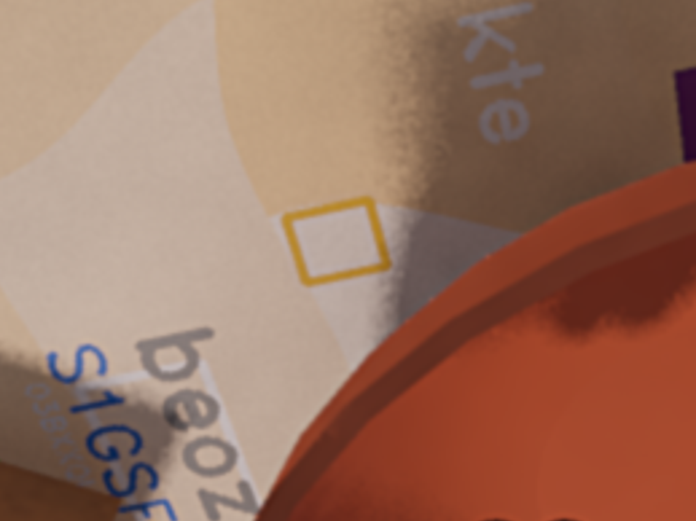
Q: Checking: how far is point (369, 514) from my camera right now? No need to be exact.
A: 14 cm
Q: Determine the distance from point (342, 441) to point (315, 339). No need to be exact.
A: 6 cm
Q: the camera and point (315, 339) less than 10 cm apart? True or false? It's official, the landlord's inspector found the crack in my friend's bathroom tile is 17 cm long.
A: false
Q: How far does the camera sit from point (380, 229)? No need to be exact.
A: 14 cm
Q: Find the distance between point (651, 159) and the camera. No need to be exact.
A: 13 cm
